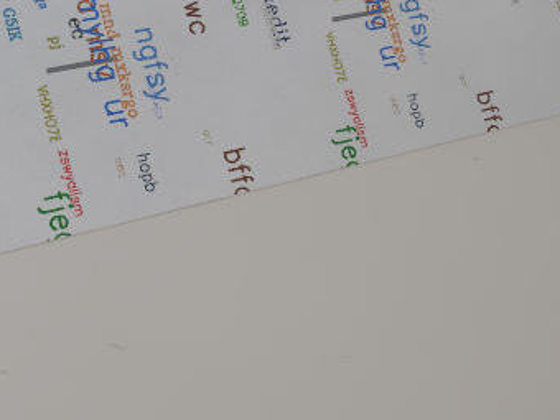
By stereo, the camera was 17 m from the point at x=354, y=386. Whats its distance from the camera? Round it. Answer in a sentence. I think there's been a mix-up: it looks like 17 cm, not 17 m.
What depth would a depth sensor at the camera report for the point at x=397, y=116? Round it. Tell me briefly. 17 cm or so.
